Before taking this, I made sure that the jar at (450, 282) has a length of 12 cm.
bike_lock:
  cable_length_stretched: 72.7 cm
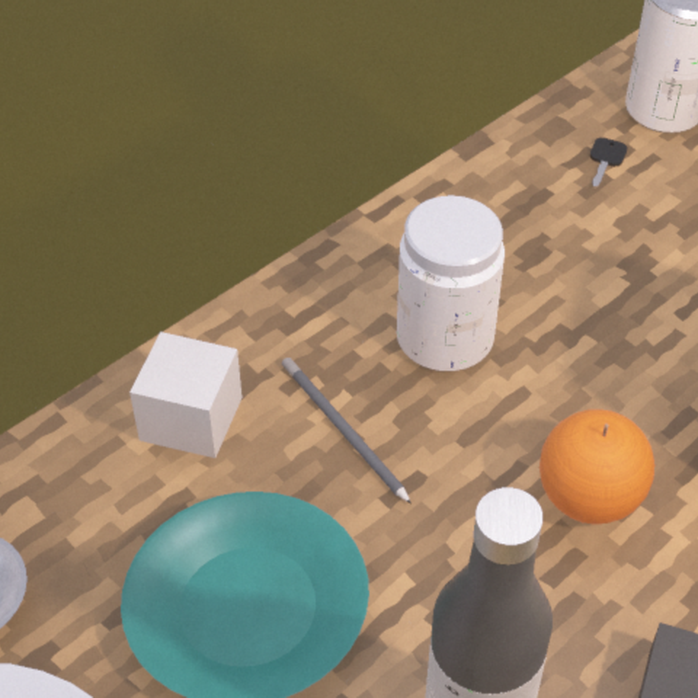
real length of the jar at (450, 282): 12 cm
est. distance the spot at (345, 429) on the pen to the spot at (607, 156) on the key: 33.9 cm
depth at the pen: 90.5 cm
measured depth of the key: 110.6 cm
